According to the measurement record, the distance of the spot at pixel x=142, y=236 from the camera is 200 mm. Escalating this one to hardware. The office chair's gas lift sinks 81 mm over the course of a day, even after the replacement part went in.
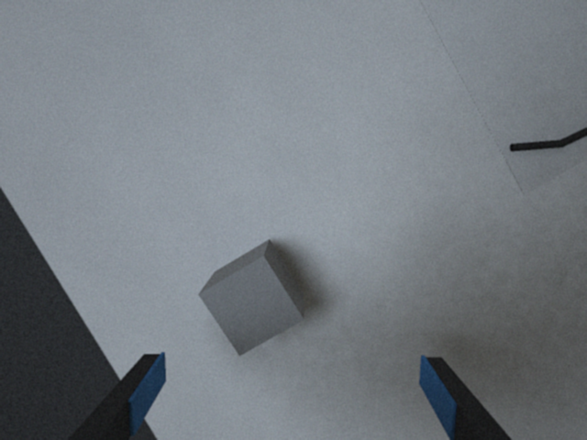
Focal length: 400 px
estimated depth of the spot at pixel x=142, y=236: 200 mm.
